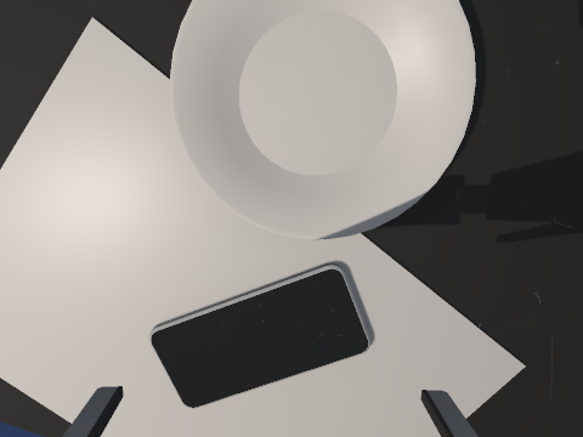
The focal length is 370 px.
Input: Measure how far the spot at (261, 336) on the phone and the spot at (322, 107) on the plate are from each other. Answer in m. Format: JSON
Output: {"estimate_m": 0.159}
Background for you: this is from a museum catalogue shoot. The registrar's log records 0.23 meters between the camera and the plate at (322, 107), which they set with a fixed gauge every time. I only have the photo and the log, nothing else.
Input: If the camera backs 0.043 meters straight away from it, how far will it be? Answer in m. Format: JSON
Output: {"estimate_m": 0.273}
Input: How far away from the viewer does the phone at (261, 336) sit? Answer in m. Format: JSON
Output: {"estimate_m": 0.262}
